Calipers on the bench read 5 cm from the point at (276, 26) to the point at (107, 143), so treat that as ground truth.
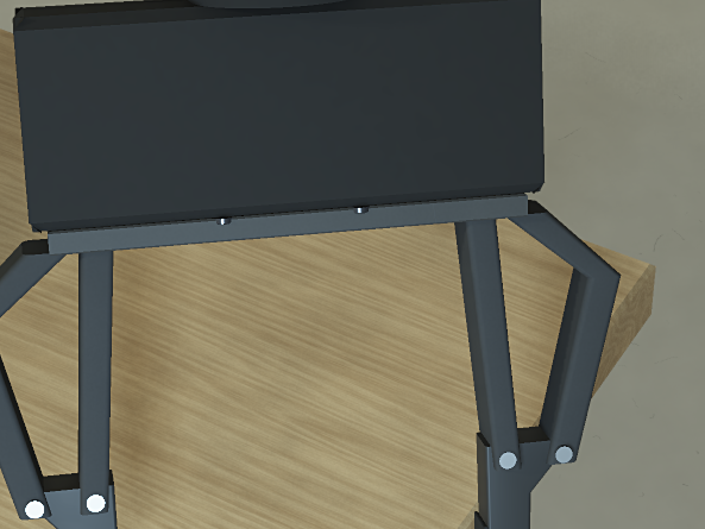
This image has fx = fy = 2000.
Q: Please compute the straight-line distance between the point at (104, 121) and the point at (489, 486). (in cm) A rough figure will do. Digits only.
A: 14
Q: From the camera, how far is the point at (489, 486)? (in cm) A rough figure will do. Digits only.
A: 53
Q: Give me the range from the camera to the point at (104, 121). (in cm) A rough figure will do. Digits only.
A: 49
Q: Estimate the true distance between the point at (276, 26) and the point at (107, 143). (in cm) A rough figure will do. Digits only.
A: 5
